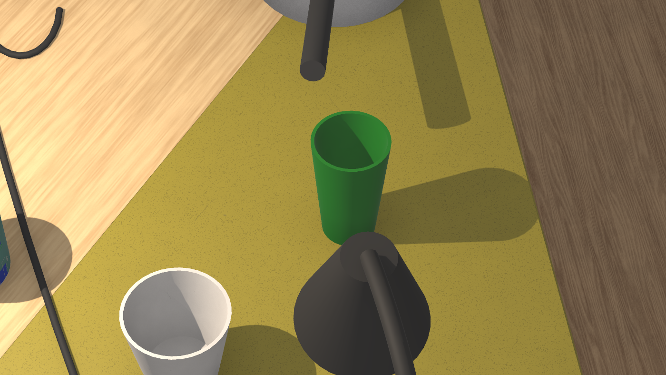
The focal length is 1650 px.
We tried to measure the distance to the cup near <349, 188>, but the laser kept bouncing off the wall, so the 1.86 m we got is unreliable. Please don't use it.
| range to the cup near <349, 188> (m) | 1.35 |
